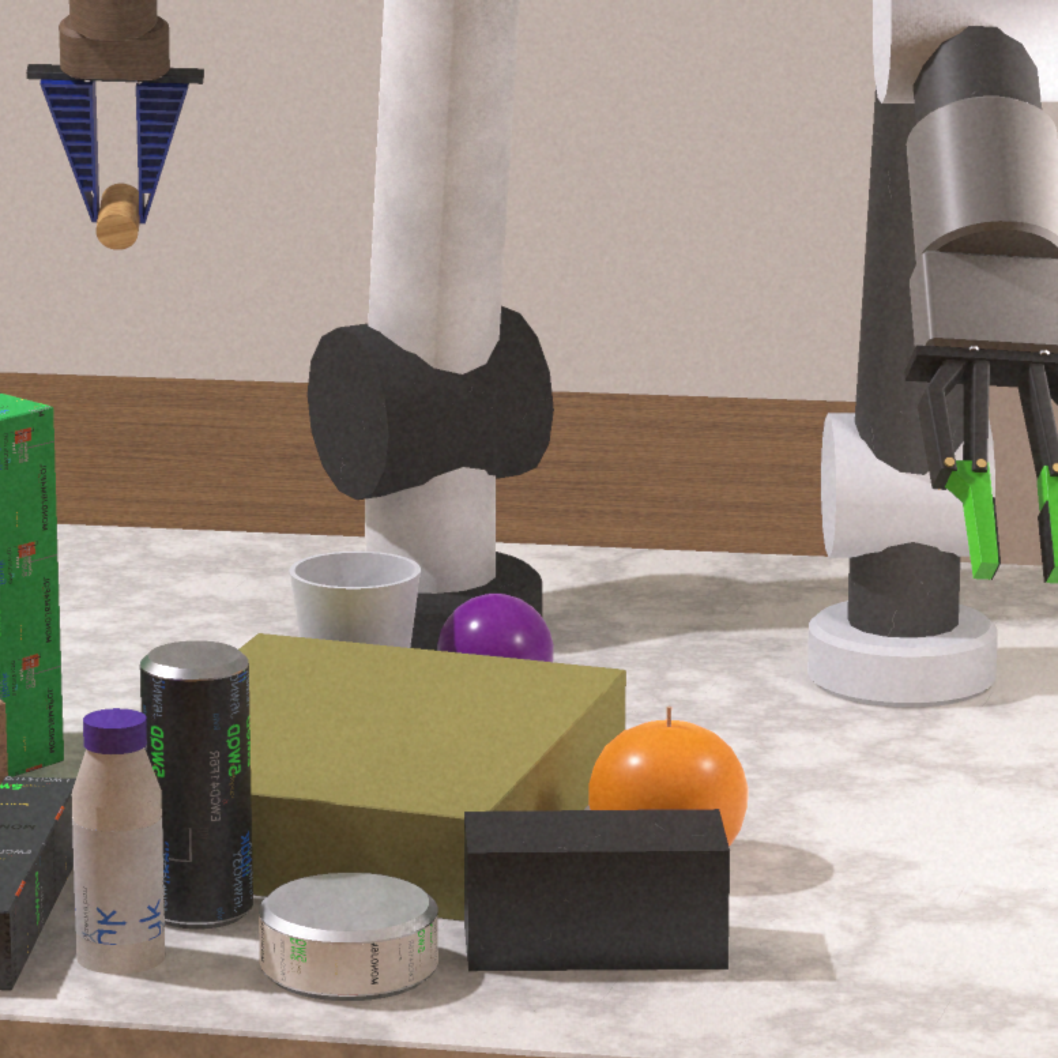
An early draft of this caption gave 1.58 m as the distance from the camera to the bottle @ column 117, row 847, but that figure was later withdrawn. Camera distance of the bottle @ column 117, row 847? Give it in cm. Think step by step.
True size ≈ 12.7 cm
Edges: (114, 708), (121, 972)
Apparent size = sqrt((121 - 114)^2 + (972 - 708)^2) = 264 px
Focal length ≈ 4260 px
Depth = focal length * true size / apparent size = 4260 * 12.7 / 264 = 204.9 cm
